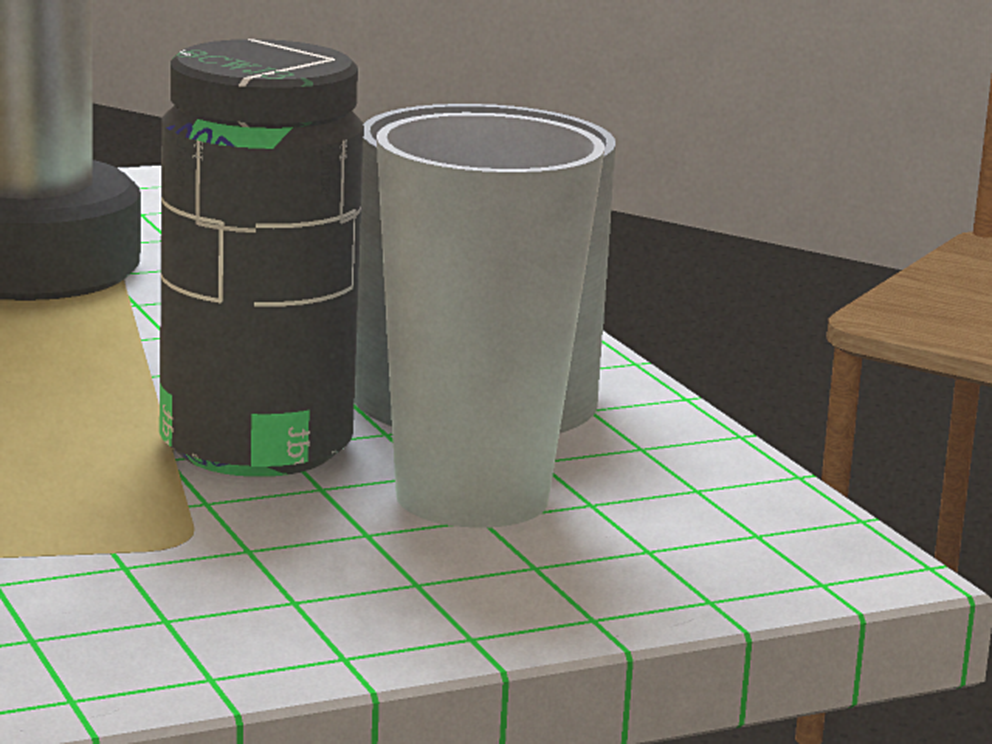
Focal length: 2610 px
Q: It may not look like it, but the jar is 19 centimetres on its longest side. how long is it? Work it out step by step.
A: Physical size = 19.0 cm (from the question)
So the length is 19.0 cm.
